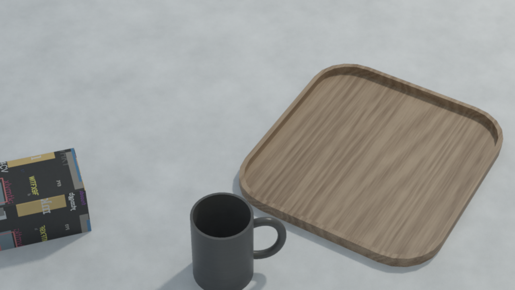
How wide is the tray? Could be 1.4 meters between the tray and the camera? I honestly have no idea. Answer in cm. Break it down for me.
Depth ≈ 138.2 cm
Opposite edges: (278, 119), (469, 203)
Size in pixels = √((469 − 278)² + (203 − 119)²) = 209 px
Focal length ≈ 1130 px
True size = depth × size in pixels ÷ focal length = 138.2 × 209 ÷ 1130 = 25.6 cm
